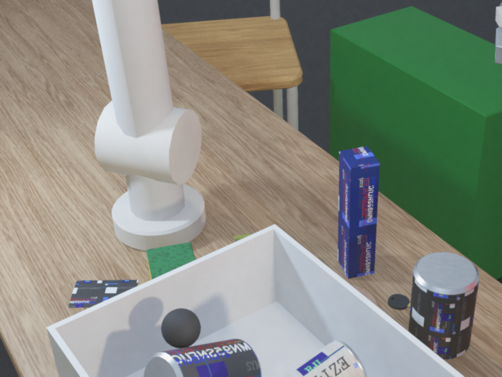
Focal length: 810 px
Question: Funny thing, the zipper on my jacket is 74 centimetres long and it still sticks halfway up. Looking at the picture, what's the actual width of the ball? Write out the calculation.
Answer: Distance from the camera ≈ 86.8 cm
Edge pixels: (161, 331), (200, 324)
Size in the image = √((200 - 161)² + (331 - 324)²) = 40 px
Physical size = distance from the camera × size in the image / focal length = 86.8 × 40 / 810 = 4.3 cm
